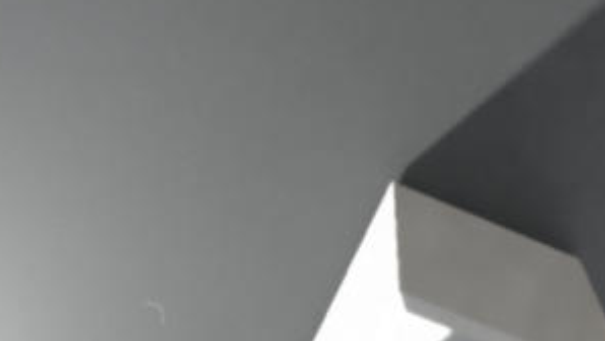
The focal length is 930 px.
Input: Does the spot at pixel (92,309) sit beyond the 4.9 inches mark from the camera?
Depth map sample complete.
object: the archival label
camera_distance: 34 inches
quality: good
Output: yes
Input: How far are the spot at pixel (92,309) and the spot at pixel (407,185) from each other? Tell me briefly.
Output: I'd say 2.1 inches.
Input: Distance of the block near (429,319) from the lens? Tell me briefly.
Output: Close to 4.1 inches.
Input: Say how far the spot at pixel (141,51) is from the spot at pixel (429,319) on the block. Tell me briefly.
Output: Estimated: 2.2 inches.
